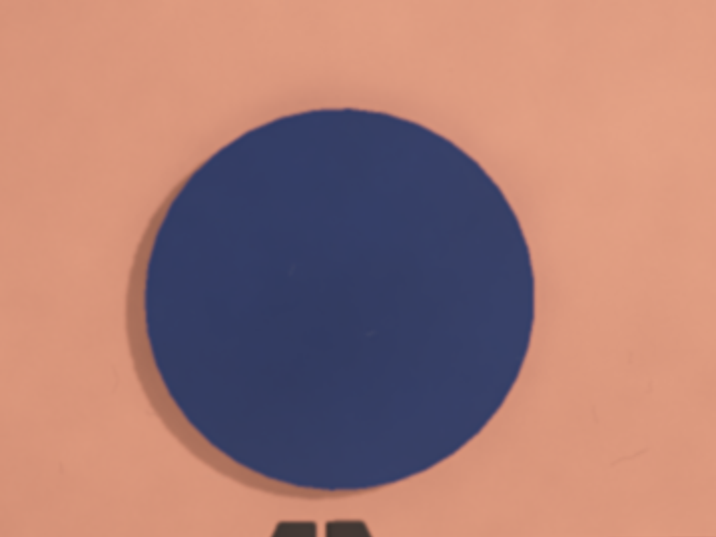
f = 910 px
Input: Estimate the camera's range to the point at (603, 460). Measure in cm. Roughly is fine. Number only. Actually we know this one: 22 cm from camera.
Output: 22
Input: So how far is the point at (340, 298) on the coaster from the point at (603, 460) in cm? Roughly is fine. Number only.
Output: 8
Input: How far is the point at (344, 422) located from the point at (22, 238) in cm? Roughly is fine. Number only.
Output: 8
